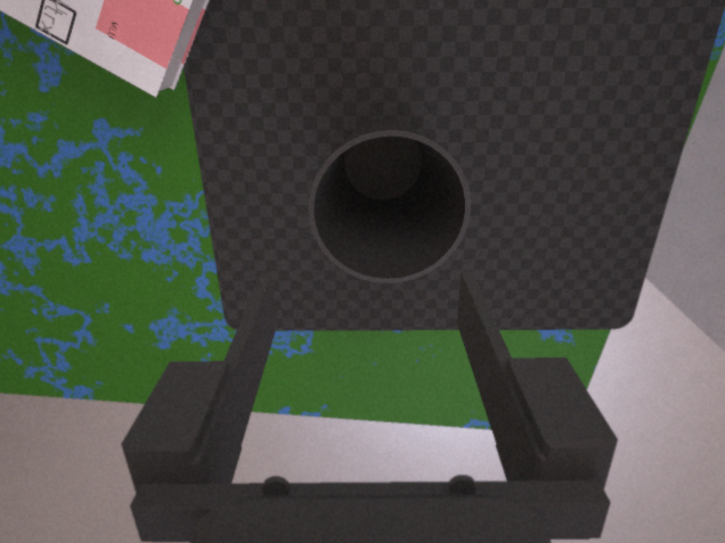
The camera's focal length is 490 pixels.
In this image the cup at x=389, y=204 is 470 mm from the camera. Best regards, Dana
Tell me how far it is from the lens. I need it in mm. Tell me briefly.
470 mm, going by the figure you gave.
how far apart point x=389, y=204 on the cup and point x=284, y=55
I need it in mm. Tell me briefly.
It comes to 160 mm.
